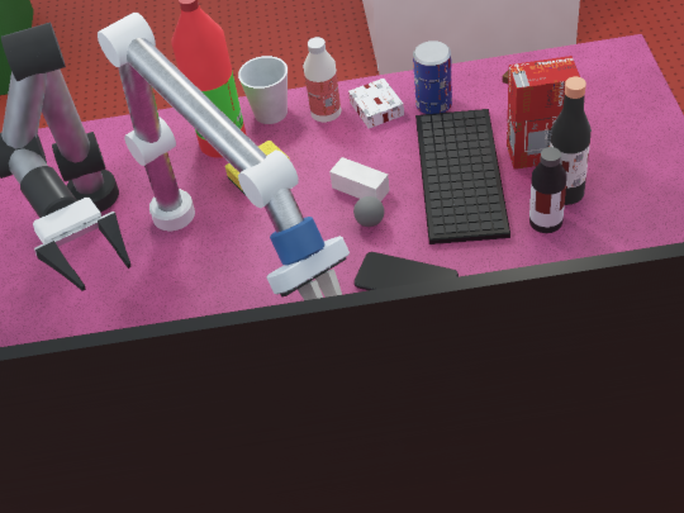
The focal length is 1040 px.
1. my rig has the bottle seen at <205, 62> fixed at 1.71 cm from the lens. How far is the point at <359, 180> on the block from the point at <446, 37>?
Roughly 1.47 m.
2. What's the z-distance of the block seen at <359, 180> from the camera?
Maybe 1.74 m.
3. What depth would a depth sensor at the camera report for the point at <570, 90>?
Around 1.55 m.
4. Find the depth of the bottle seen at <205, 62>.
I think there's been a mix-up: it looks like 1.71 m, not 1.71 cm.
